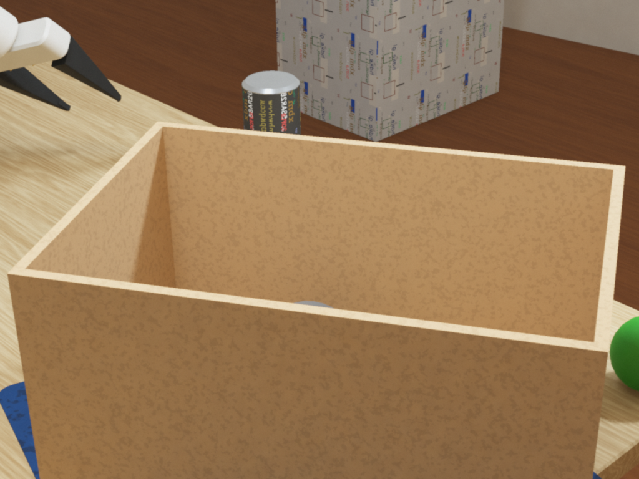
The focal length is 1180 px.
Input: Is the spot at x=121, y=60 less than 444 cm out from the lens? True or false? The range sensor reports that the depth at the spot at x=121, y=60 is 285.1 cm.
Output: true
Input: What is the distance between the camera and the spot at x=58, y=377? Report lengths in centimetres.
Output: The camera is 60.2 cm from the spot at x=58, y=377.
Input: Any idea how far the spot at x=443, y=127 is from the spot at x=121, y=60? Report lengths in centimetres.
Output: I get 85.5 cm.
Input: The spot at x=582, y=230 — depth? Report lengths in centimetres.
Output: 69.8 cm.
